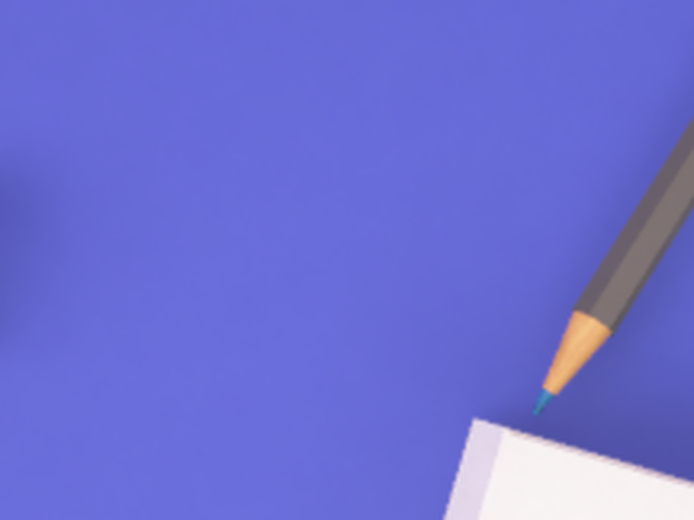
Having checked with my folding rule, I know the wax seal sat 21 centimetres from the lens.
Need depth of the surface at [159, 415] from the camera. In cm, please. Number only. 17.7
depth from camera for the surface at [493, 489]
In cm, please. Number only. 15.4
